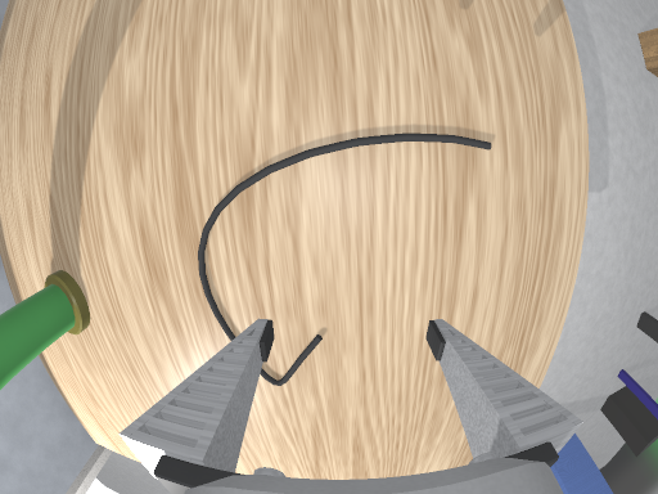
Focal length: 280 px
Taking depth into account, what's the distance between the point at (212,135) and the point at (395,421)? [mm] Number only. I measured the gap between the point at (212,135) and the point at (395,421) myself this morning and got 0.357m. 357
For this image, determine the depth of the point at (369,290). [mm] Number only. 234
